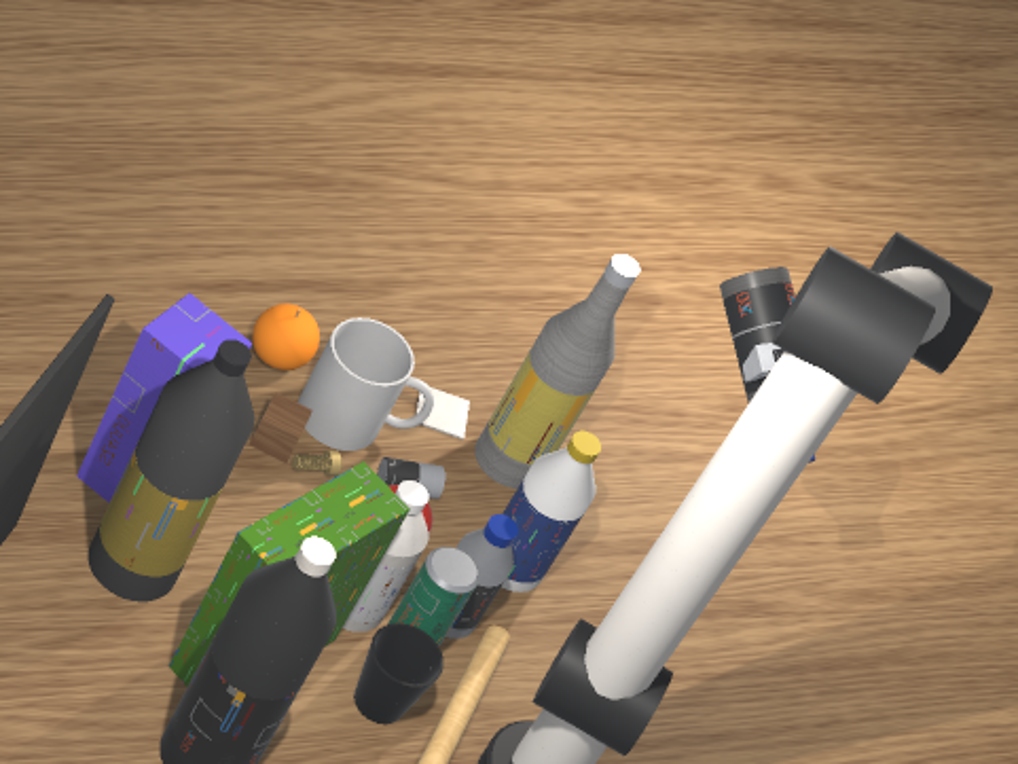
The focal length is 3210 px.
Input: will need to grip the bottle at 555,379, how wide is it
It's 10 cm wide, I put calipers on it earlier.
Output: 10 cm
